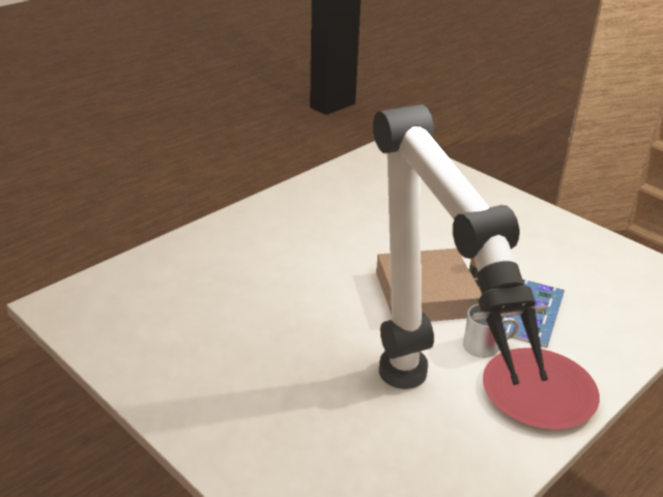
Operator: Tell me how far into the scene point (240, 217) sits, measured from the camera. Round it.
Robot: Approximately 210 cm
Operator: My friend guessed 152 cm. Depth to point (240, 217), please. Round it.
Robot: Approximately 210 cm
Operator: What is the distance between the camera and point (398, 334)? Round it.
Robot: Approximately 154 cm
